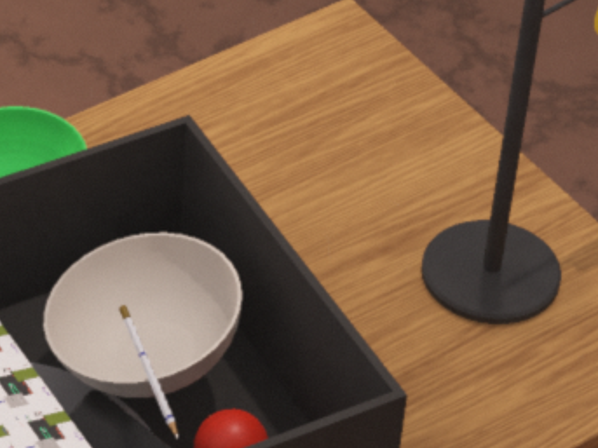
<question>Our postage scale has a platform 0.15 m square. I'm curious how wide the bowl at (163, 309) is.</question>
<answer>Approx. 0.18 m</answer>
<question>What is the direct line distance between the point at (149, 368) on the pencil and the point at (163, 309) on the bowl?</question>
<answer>Approx. 0.15 m</answer>
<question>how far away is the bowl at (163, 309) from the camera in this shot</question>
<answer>Approx. 2.68 m</answer>
